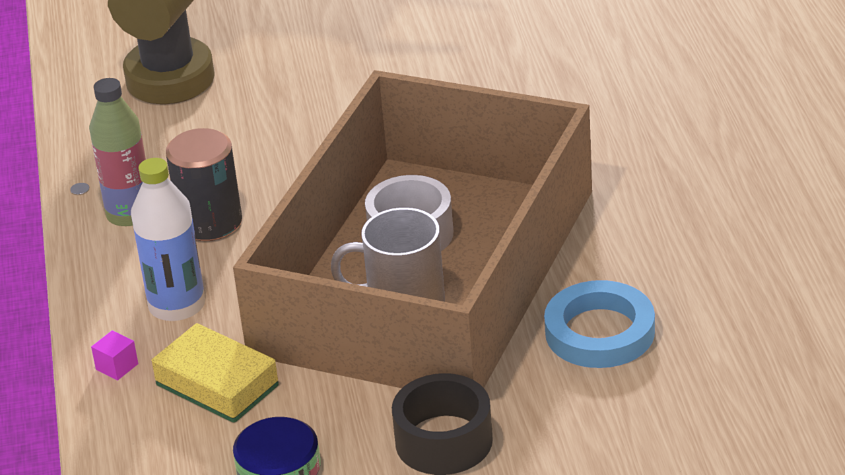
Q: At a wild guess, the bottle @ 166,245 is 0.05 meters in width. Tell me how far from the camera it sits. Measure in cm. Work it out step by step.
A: Actual size ≈ 6.1 cm
Endpoints: (137, 244), (194, 233)
Apparent size = √((194 - 137)² + (244 - 233)²) = 58 px
Focal length ≈ 2330 px
Distance from the camera = focal length · actual size / apparent size = 2330 · 6.1 / 58 = 245.1 cm
